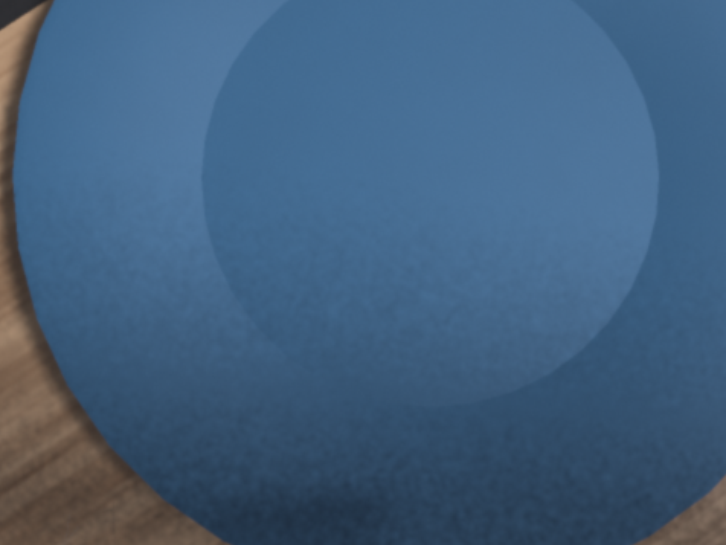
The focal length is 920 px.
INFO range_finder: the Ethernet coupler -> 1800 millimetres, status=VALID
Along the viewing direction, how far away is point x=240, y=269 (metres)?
Approximately 0.259 m
